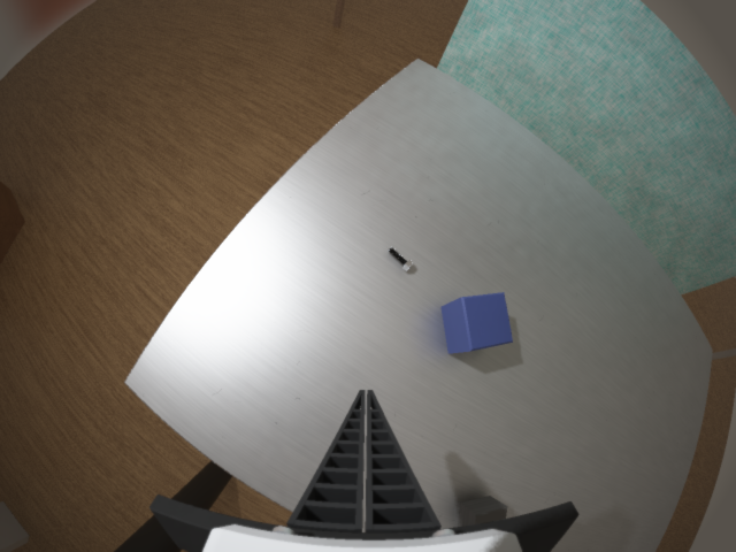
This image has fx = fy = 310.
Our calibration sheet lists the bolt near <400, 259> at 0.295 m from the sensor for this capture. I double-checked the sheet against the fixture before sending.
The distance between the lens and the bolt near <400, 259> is 0.295 m.
